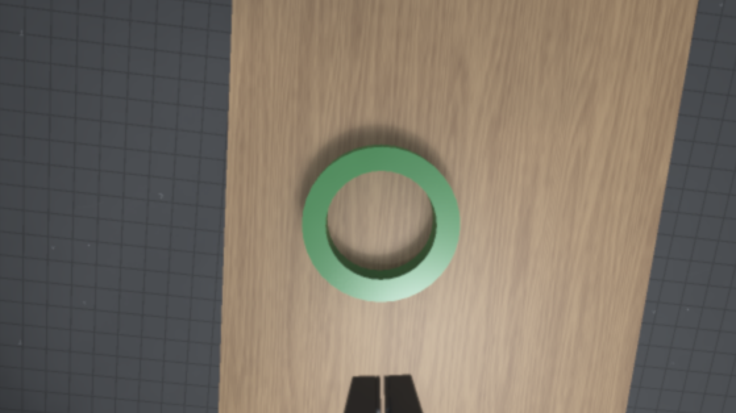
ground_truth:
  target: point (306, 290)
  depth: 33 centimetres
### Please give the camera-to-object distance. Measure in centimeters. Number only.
33

